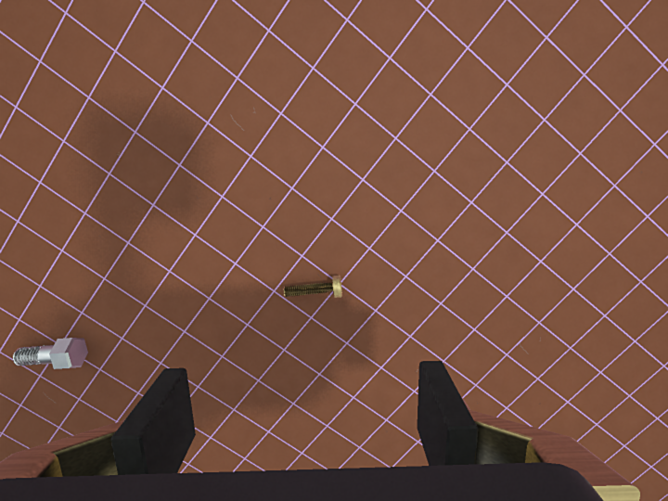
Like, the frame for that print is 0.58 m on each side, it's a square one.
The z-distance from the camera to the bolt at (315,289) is 0.19 m.
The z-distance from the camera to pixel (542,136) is 0.18 m.
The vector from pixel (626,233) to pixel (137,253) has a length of 0.25 m.
